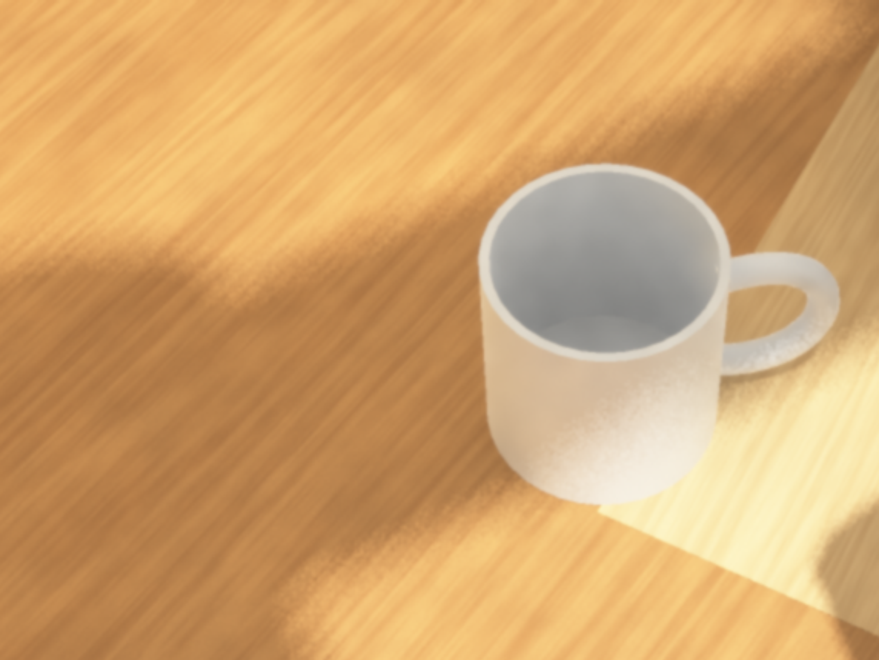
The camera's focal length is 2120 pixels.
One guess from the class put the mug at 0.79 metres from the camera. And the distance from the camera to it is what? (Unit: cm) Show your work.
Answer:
Actual span ≈ 10.1 cm
Edge pixels: (495, 440), (715, 217)
Apparent span = sqrt((715 - 495)^2 + (440 - 217)^2) = 313 px
Distance from the camera = focal length * actual span / apparent span = 2120 * 10.1 / 313 = 68.4 cm
